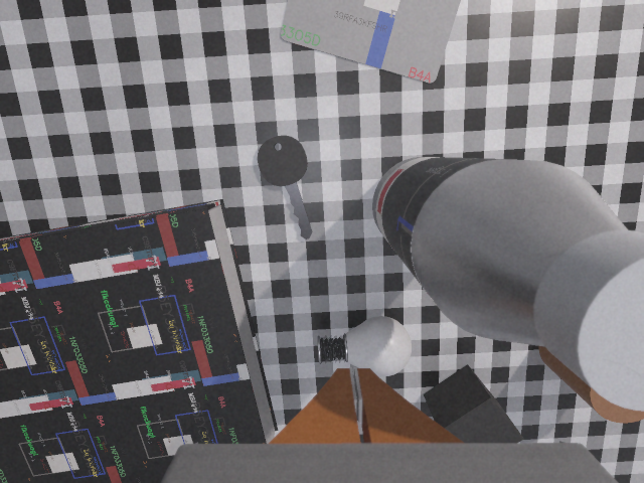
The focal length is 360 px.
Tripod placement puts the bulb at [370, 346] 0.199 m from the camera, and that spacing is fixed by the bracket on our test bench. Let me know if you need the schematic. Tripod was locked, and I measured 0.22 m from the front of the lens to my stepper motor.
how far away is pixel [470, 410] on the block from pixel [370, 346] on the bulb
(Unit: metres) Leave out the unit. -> 0.069
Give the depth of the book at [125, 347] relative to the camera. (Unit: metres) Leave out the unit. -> 0.197
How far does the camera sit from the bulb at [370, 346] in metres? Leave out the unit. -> 0.199
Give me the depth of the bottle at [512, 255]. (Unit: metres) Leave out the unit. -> 0.081
